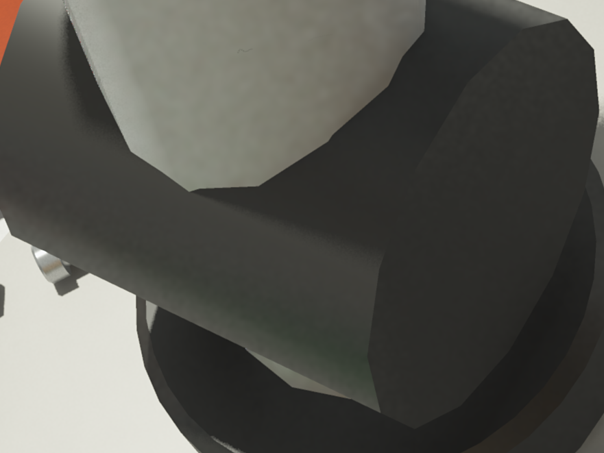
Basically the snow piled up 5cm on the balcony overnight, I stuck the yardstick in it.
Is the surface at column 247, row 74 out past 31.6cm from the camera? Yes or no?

yes

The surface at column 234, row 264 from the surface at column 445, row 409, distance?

Approximately 6.3cm.

